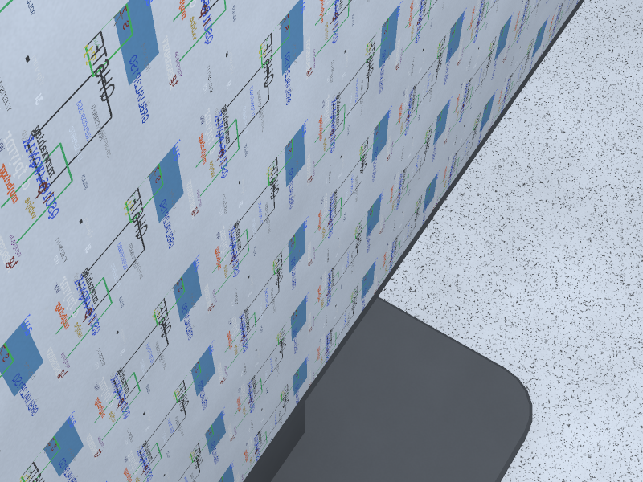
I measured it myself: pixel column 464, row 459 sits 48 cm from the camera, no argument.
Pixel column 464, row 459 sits 48 cm from the camera.
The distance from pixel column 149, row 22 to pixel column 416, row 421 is 32.6 cm.
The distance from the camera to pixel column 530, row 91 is 58.6 cm.
